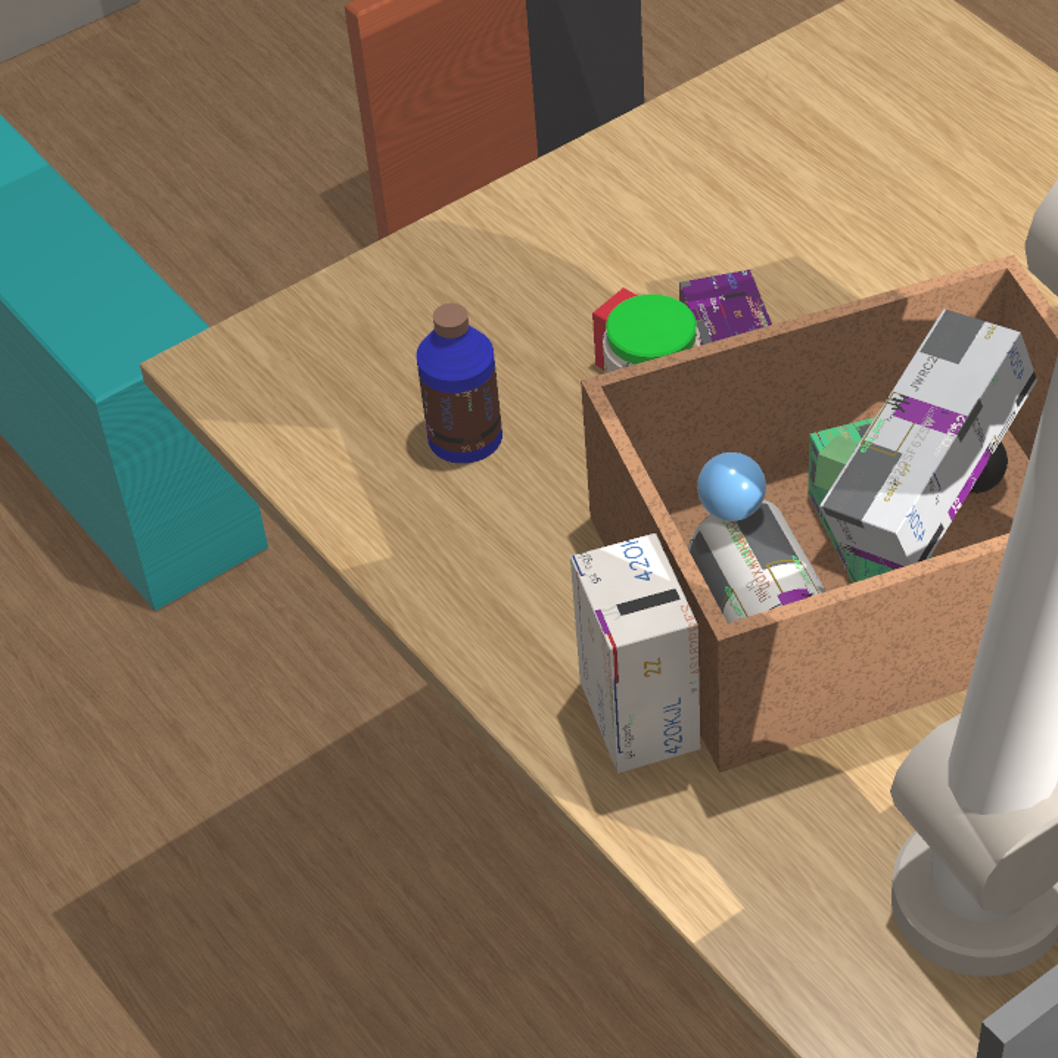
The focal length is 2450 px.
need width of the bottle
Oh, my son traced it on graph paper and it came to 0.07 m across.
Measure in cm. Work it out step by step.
True size = 7.0 cm, as given
So the width is 7.0 cm.
